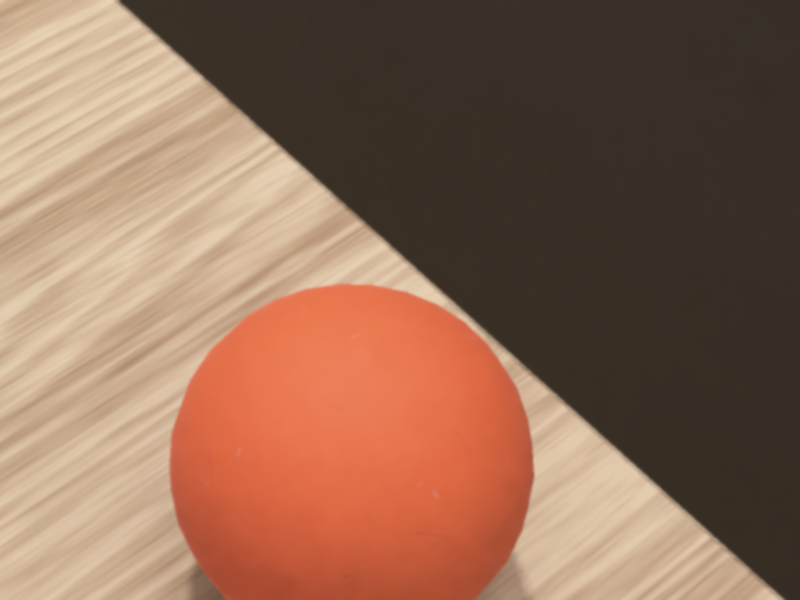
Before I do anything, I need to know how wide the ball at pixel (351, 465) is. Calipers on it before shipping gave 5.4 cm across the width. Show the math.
Physical span = 5.4 cm (from the question)
Answer: 5.4 cm
